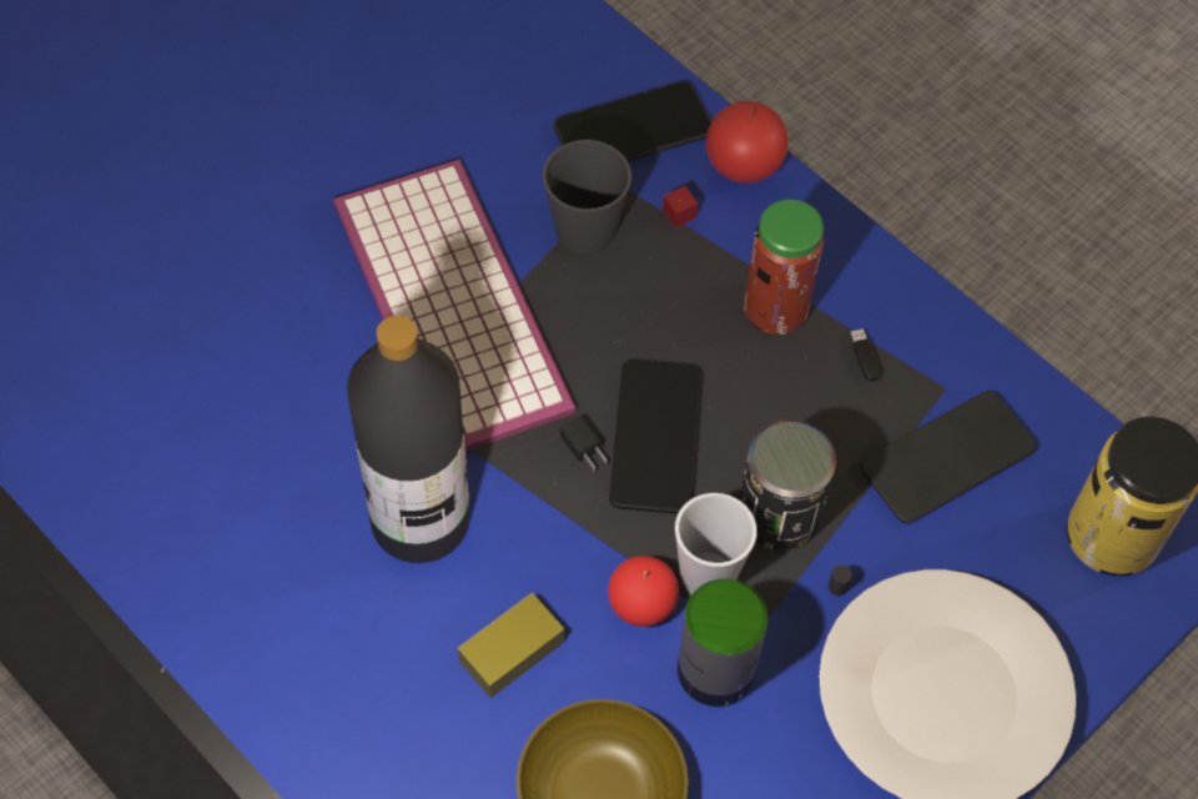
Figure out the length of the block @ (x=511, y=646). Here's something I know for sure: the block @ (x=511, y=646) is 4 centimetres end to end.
4 centimetres.

